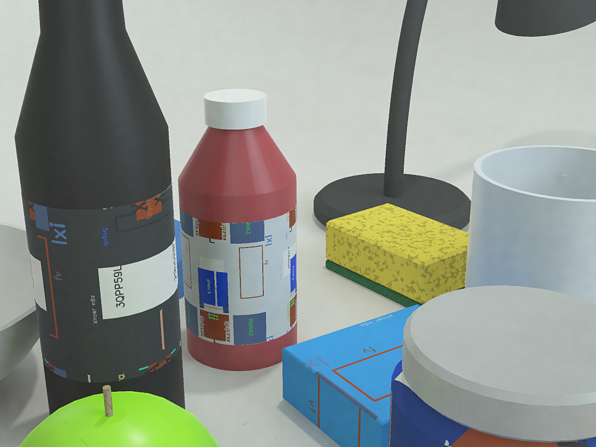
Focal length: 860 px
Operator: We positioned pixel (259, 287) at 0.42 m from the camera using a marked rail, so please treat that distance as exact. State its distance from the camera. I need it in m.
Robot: 0.42 m
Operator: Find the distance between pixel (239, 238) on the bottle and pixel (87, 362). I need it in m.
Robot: 0.098 m
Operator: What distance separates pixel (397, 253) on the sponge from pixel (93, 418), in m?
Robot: 0.259 m
